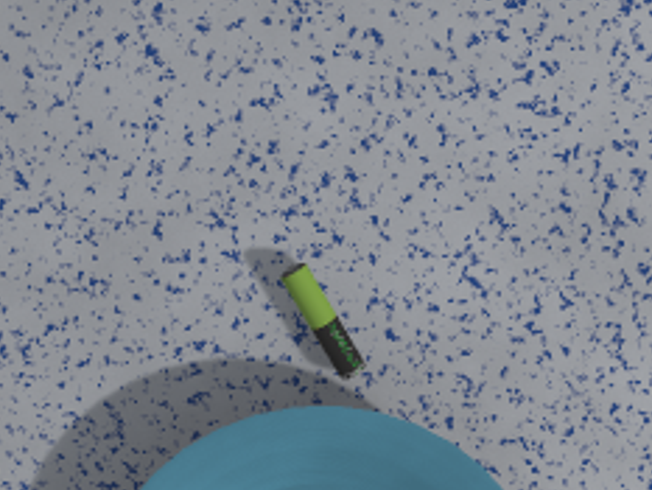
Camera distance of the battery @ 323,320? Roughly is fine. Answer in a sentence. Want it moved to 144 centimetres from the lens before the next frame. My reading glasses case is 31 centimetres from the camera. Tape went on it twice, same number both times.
The depth is 34 centimetres.

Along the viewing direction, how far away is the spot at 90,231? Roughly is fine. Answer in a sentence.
It's 34 centimetres away.

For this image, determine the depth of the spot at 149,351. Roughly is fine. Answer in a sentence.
I'd estimate 35 centimetres.

